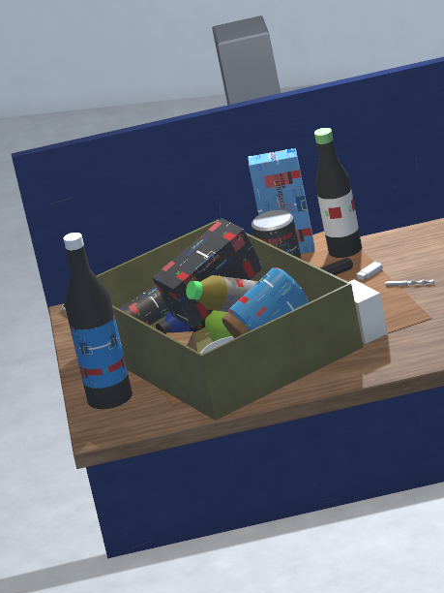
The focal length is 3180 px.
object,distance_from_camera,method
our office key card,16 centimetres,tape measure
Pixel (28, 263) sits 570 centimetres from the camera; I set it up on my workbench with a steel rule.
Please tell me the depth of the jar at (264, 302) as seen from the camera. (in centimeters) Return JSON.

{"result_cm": 396}

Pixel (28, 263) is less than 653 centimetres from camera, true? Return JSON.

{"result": true}

